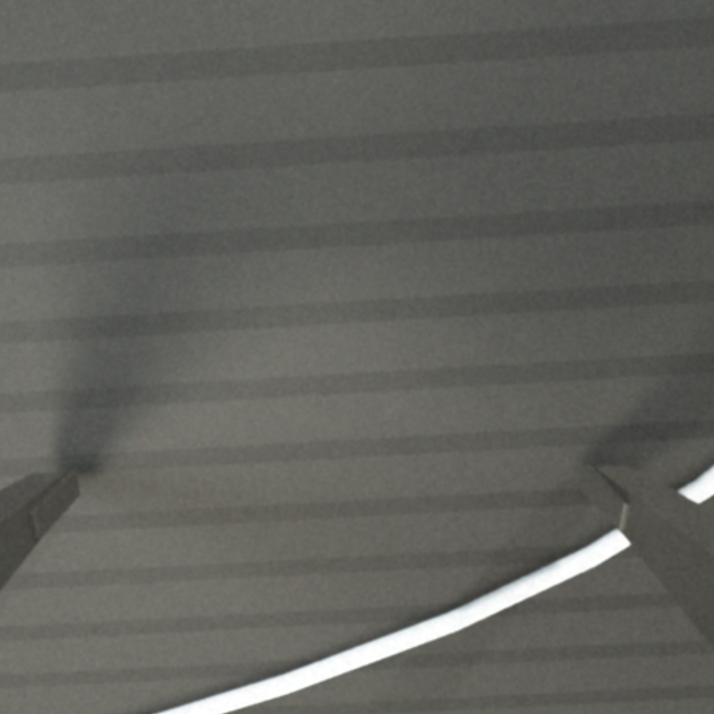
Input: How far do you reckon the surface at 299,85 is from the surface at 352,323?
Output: 41 mm
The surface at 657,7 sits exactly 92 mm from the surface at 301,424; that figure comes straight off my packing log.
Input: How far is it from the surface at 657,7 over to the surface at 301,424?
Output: 92 mm
